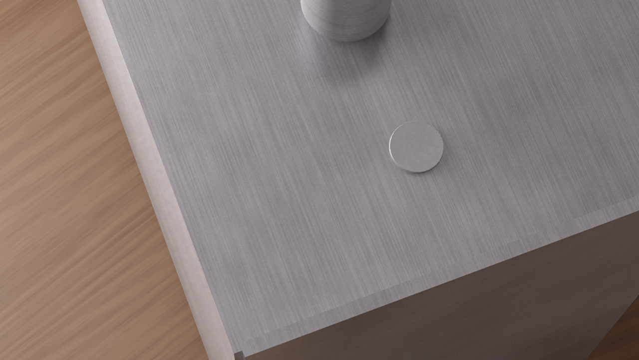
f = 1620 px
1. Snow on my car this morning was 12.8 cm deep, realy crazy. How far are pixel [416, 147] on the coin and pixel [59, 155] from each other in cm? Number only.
43.4
